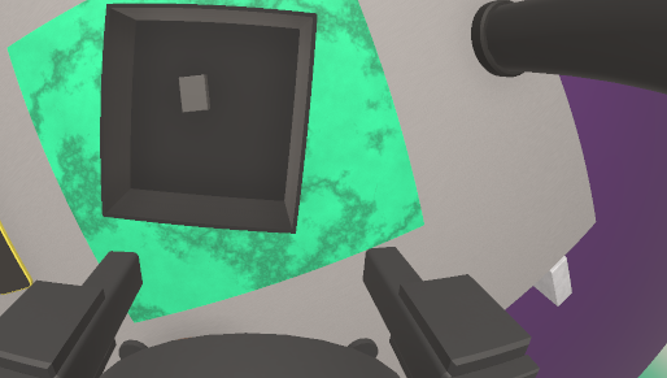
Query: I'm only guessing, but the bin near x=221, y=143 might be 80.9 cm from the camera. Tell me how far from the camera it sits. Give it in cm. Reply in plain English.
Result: Its depth is about 35 cm.
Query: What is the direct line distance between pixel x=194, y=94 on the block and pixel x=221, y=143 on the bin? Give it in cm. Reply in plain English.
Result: approx 6 cm
